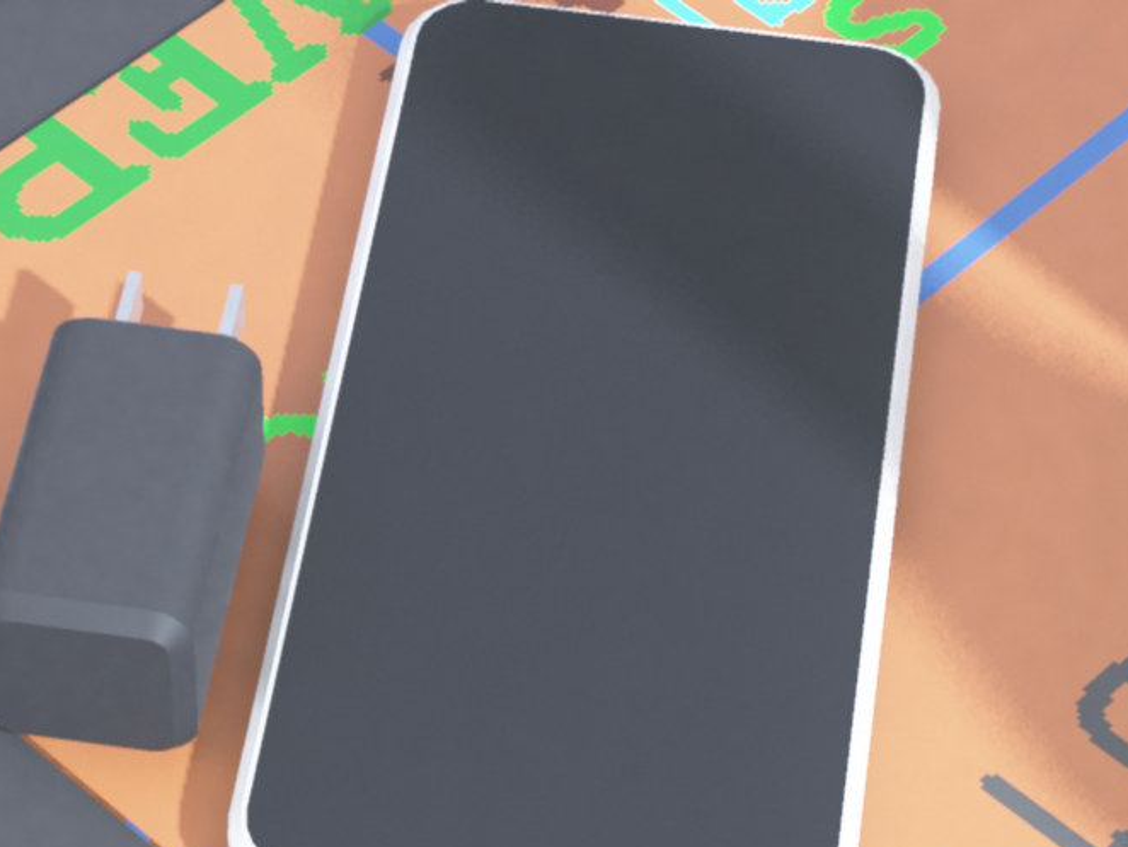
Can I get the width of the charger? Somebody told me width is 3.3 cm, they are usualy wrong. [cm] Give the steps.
Depth ≈ 50.9 cm
Endpoints: (11, 480), (244, 537)
Size in the image = sqrt((244 - 11)^2 + (537 - 480)^2) = 240 px
Focal length ≈ 4400 px
Actual size = depth * size in the image / focal length = 50.9 * 240 / 4400 = 2.8 cm
